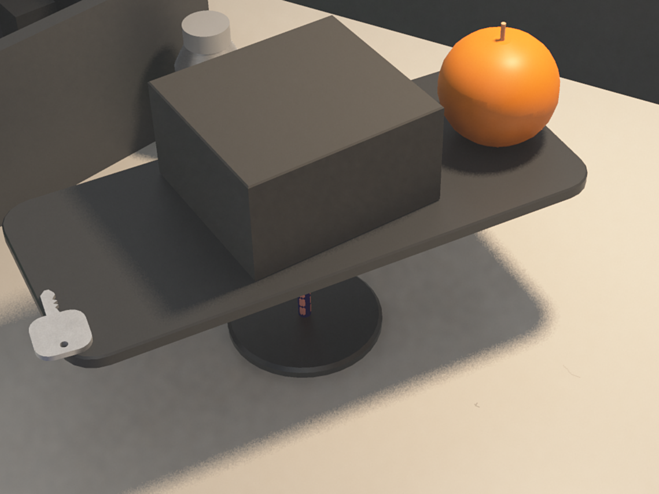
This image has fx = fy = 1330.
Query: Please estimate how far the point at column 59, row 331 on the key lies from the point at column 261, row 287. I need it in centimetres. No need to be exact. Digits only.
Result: 10
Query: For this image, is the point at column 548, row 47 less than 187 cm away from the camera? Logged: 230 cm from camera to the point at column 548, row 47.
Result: nope
